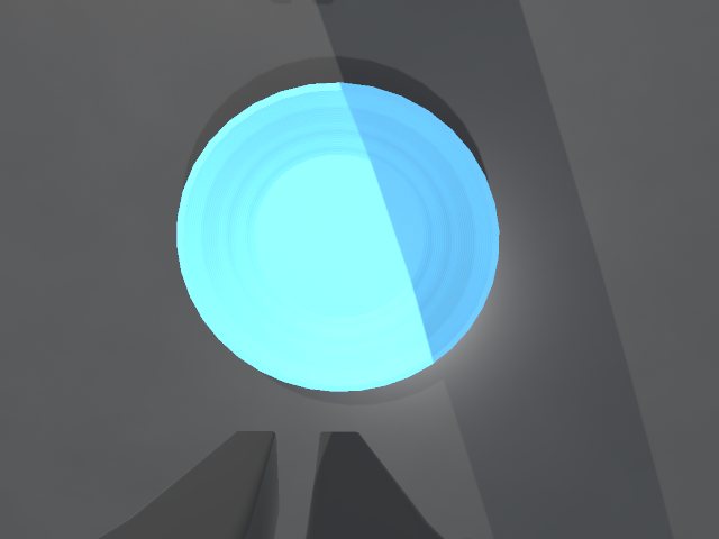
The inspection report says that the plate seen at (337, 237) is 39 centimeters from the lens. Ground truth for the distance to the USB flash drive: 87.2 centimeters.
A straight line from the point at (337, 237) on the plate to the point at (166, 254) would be 11.9 centimeters long.
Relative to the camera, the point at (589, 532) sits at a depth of 47.6 centimeters.
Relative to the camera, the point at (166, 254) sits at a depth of 40.2 centimeters.
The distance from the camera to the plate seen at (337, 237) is 39 centimeters.
